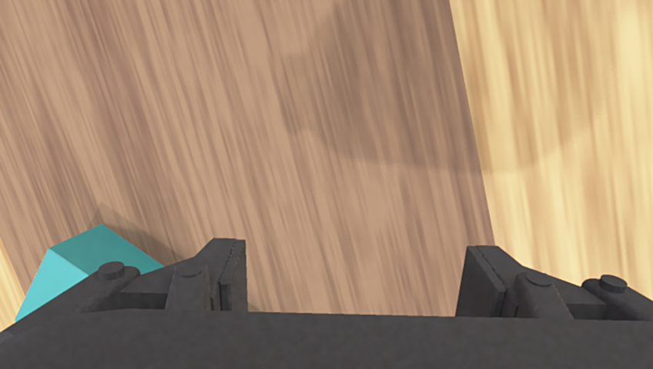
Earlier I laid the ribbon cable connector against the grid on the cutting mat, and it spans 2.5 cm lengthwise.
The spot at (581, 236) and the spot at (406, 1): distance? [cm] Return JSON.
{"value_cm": 12.8}
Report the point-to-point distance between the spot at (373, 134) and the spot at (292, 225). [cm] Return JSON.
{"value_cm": 5.9}
